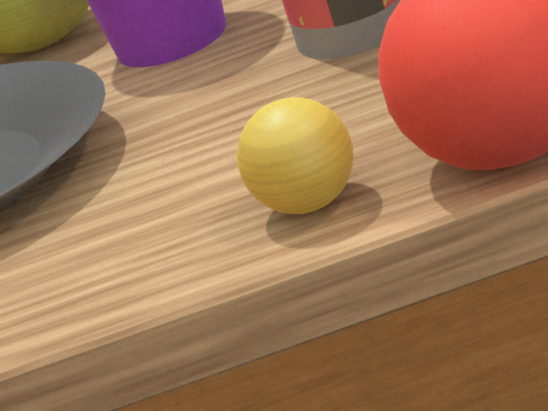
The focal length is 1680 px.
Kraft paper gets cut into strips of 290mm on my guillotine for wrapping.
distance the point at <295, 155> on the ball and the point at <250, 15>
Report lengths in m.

About 0.236 metres.

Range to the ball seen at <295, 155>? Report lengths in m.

About 0.596 metres.

